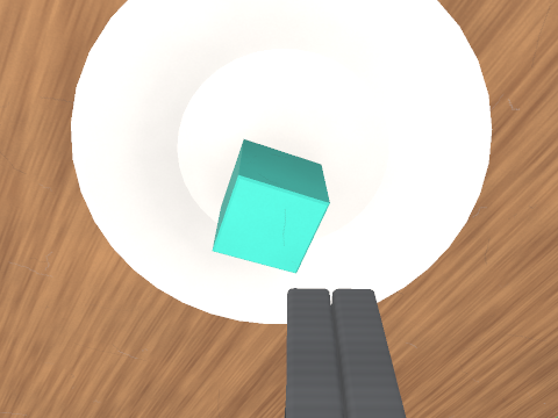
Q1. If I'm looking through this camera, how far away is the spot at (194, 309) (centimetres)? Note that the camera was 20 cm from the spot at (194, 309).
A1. 20 centimetres.

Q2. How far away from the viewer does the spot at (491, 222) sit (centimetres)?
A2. 17.8 centimetres.

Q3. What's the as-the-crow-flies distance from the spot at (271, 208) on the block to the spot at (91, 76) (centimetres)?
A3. 6.4 centimetres.

